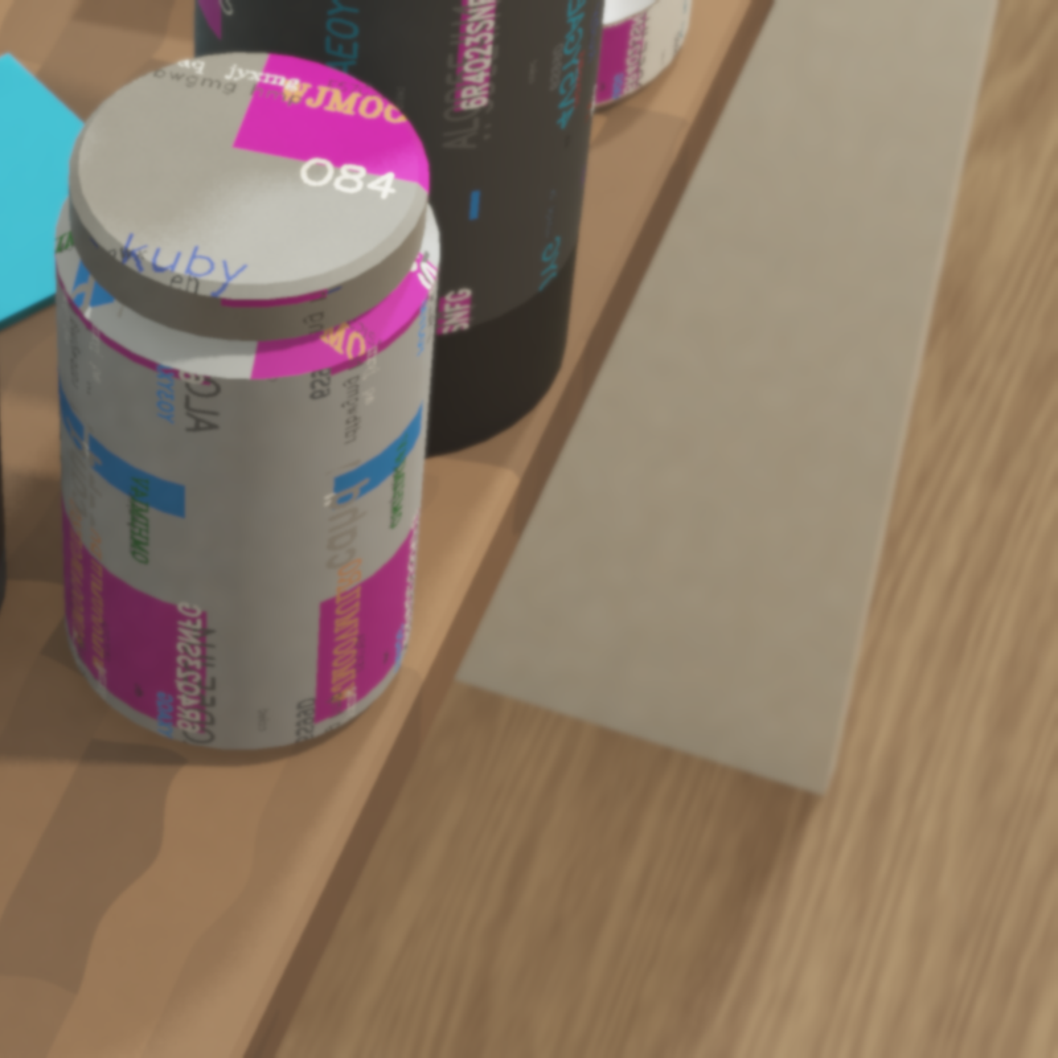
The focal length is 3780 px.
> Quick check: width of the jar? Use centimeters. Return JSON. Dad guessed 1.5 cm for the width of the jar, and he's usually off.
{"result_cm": 7.3}
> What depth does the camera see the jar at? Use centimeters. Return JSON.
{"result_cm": 71.3}
